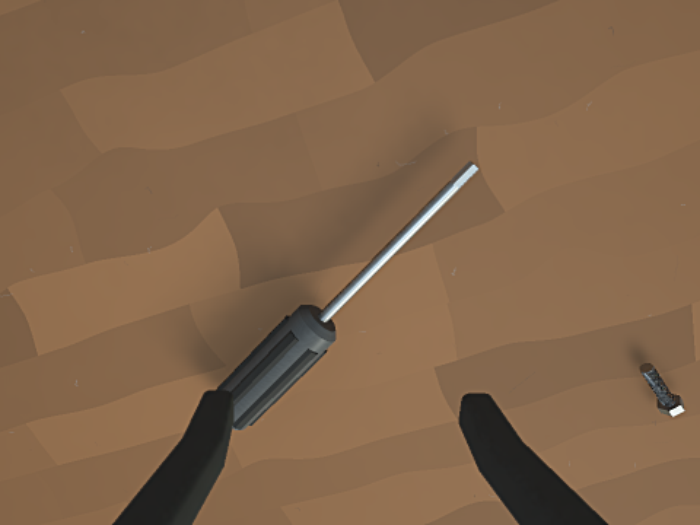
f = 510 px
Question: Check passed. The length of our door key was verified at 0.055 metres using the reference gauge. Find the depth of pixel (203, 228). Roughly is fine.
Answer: 0.21 metres.

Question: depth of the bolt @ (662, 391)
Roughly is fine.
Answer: 0.24 metres.

